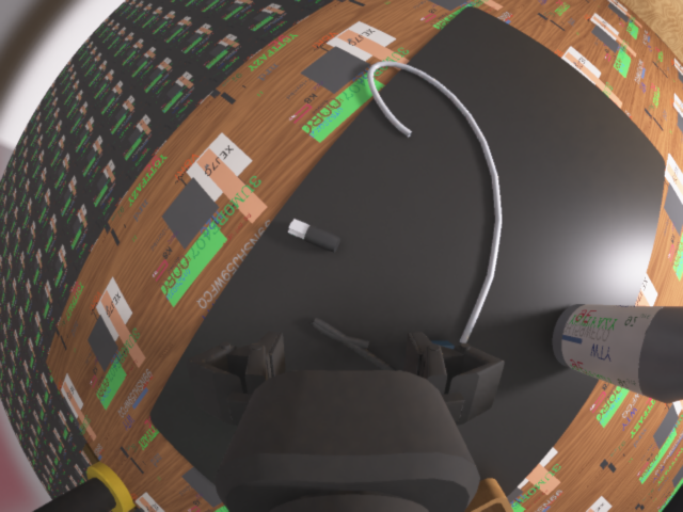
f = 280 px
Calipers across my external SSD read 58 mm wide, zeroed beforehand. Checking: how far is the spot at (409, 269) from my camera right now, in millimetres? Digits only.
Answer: 216
